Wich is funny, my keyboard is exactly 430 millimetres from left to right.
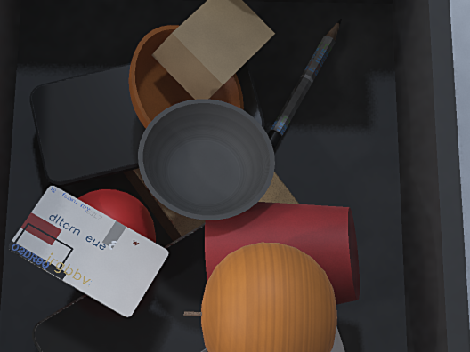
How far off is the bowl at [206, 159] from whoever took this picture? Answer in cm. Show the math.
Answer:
Physical size ≈ 8.2 cm
Edges: (160, 113), (252, 205)
Apparent size = √((252 − 160)² + (205 − 113)²) = 130 px
Focal length ≈ 1610 px
Depth = focal length × physical size / apparent size = 1610 × 8.2 / 130 = 101.6 cm
